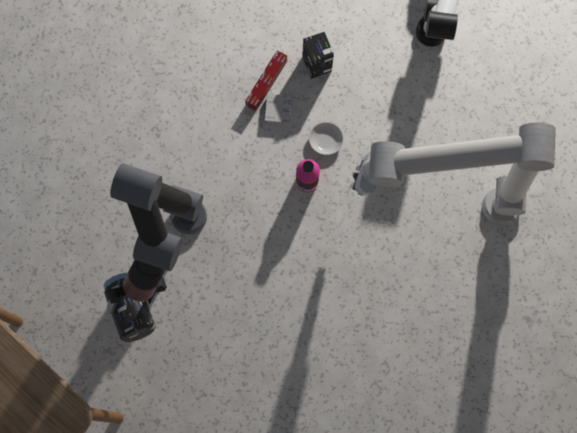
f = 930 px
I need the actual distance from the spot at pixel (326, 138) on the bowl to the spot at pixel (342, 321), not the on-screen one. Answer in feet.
approx 1.7 feet
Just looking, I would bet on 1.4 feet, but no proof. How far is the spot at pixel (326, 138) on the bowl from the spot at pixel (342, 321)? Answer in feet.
I get 1.7 feet.
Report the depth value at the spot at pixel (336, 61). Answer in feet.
About 8.9 feet from the camera.
